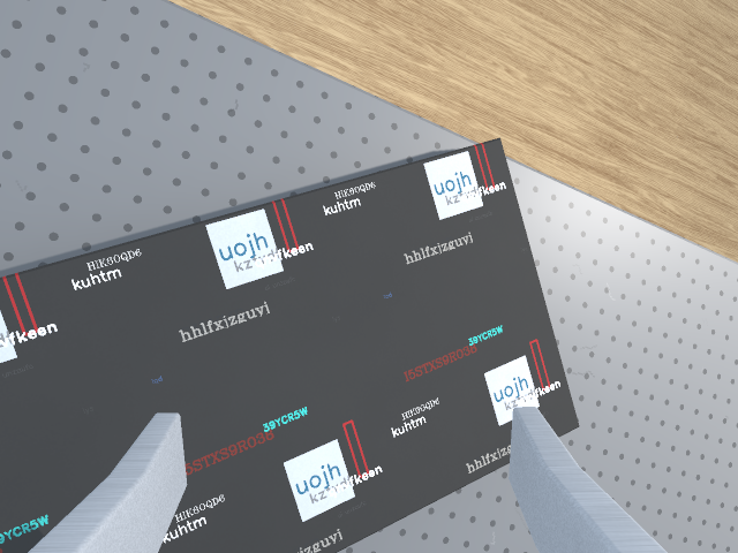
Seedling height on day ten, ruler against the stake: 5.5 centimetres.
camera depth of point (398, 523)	26 centimetres
